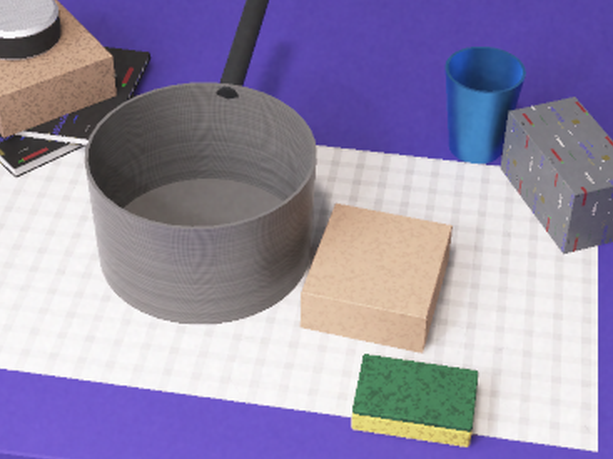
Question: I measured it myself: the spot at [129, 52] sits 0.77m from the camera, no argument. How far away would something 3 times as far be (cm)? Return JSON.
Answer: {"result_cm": 231}

